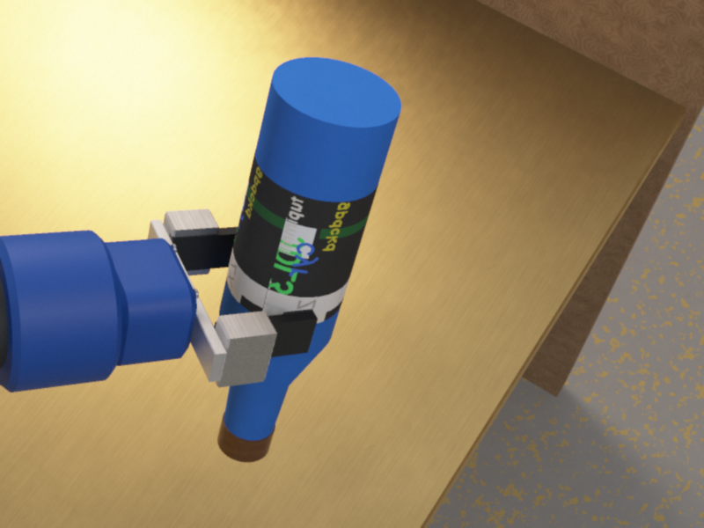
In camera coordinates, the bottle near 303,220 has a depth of 0.53 m.
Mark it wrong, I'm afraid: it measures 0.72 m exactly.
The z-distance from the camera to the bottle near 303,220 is 0.72 m.
